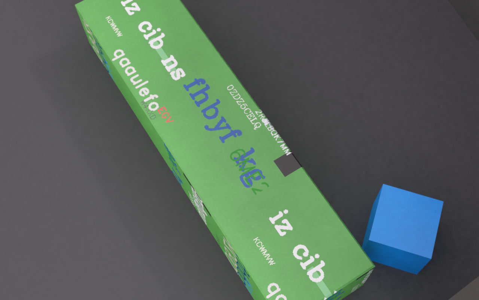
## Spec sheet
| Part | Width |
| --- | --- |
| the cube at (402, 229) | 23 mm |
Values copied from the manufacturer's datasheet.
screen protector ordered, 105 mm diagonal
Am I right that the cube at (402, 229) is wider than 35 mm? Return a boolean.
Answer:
false
